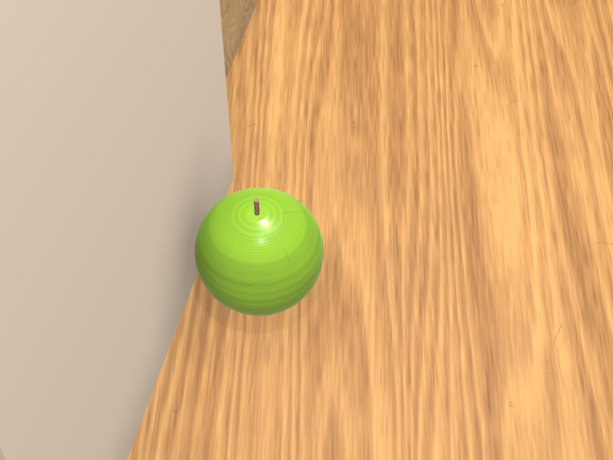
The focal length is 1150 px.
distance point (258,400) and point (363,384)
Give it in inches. That's roughly 2.1 inches.
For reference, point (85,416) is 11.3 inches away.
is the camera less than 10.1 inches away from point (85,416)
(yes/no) No.
